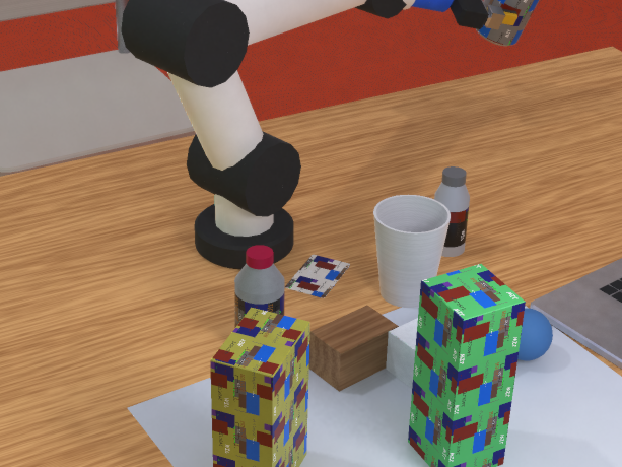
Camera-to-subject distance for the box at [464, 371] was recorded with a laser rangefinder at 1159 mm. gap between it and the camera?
1159 mm.

